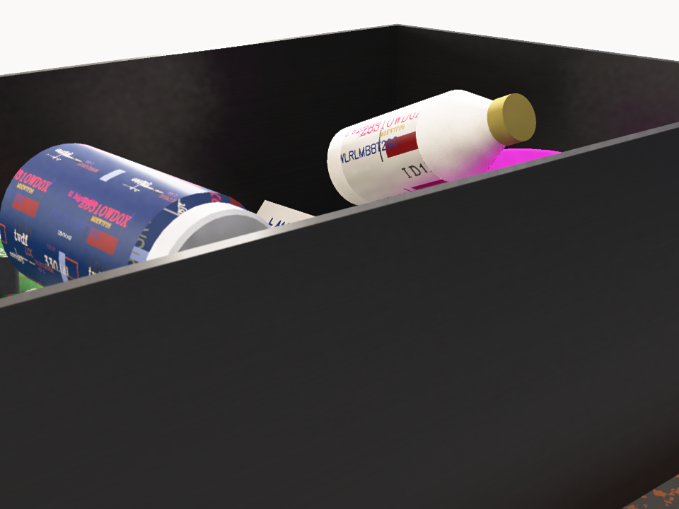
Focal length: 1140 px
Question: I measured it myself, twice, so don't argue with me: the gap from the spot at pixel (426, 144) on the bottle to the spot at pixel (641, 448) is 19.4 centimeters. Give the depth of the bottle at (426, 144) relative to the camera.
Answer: It's 62.1 centimeters away.

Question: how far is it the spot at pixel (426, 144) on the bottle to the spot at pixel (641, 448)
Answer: The stated value is 19.4 centimeters.

